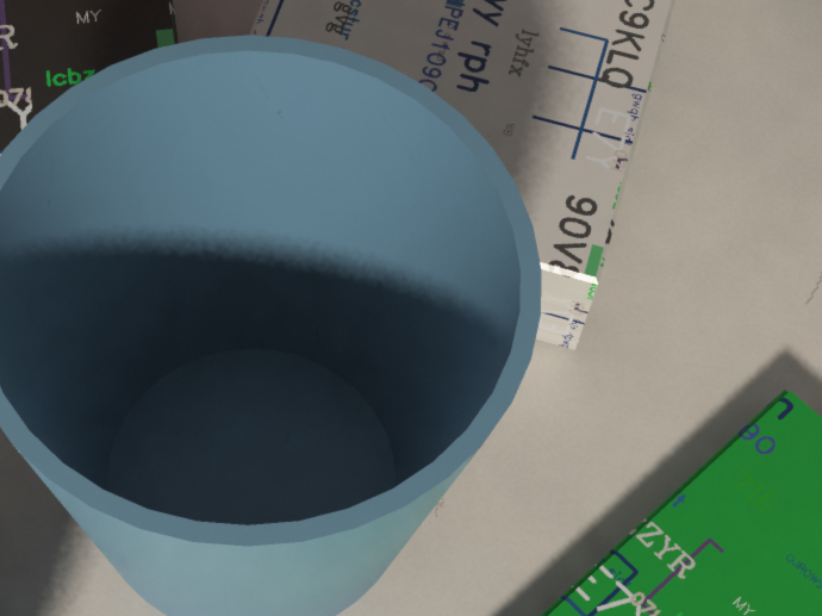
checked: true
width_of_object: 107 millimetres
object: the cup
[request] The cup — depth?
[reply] 402 millimetres
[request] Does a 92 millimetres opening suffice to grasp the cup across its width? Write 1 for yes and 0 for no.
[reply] 0
